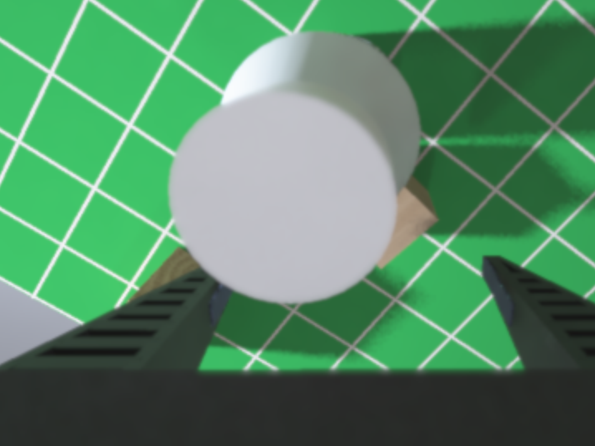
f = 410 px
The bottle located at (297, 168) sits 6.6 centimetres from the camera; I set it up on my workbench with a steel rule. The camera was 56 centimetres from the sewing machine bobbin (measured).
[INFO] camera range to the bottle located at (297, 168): 6.6 centimetres
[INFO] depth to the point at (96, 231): 28.1 centimetres
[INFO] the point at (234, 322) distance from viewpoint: 29.5 centimetres
